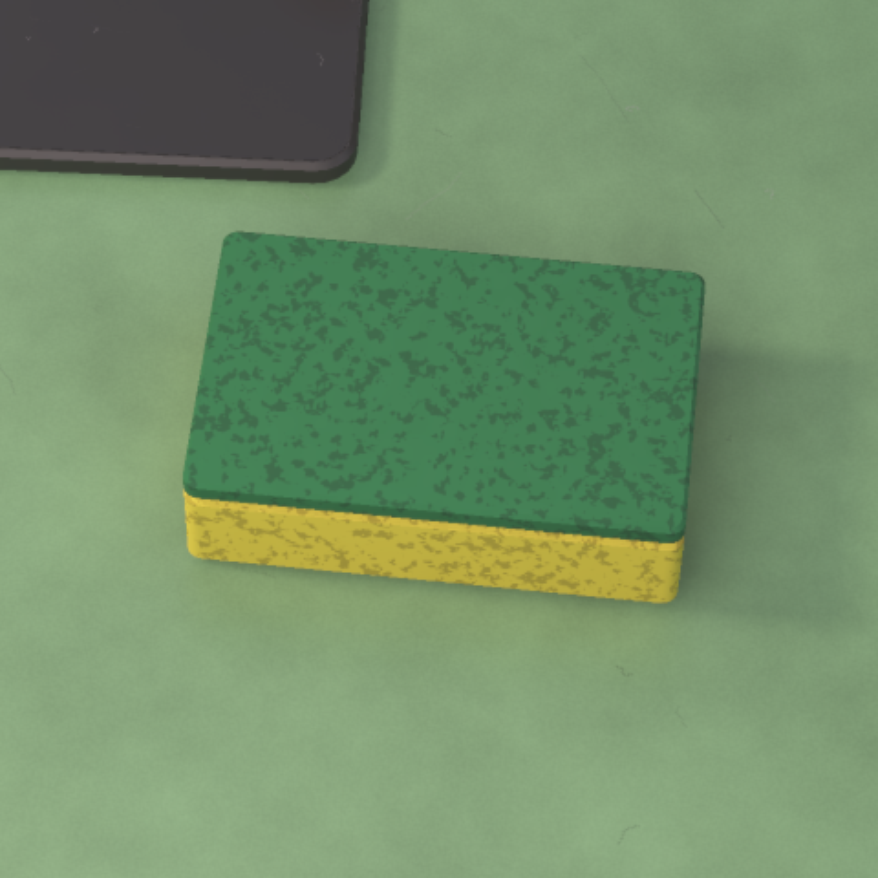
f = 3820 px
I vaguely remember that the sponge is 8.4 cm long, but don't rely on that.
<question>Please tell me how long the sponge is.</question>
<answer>11.4 cm</answer>
